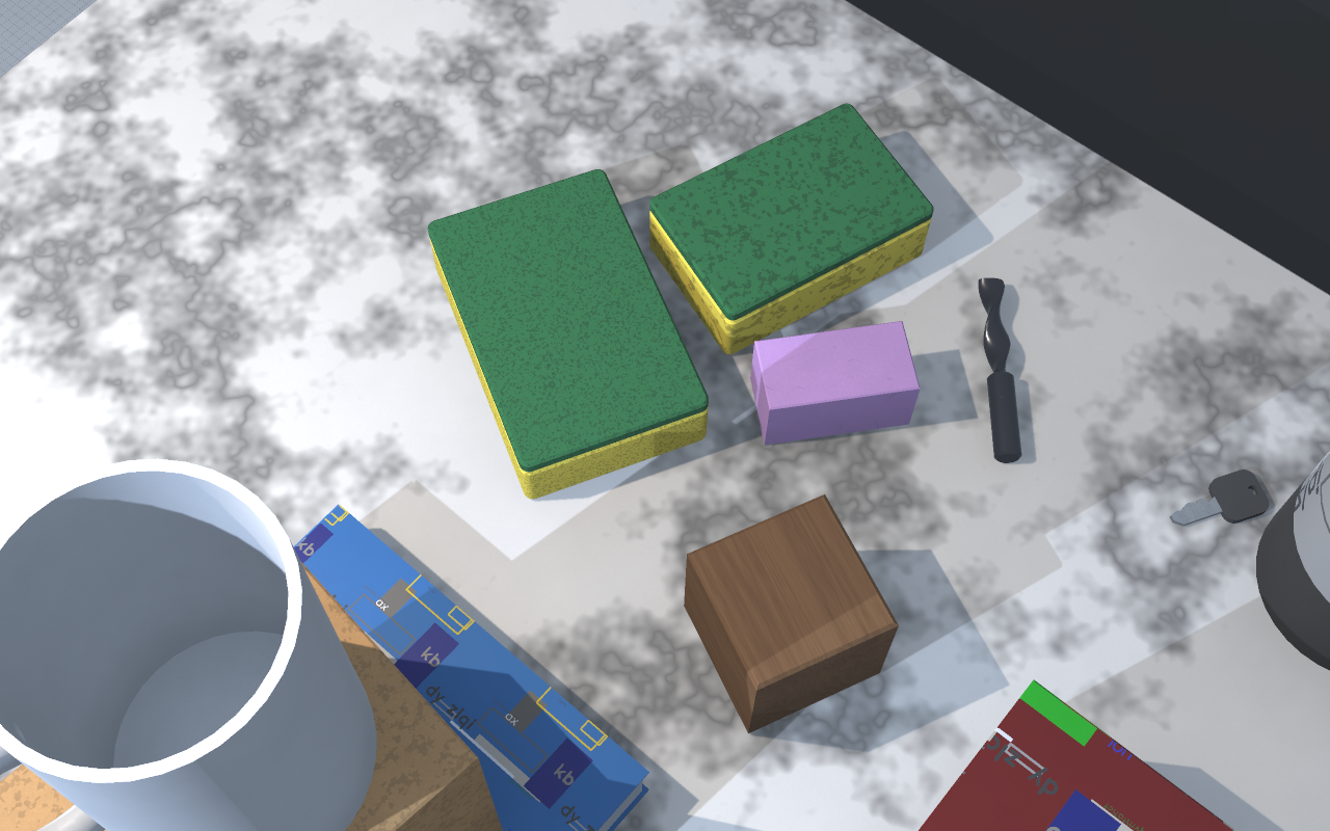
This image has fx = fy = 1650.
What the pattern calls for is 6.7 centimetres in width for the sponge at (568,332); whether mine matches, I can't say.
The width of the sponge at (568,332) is 7.5 centimetres.
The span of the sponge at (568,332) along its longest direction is 11.6 centimetres.
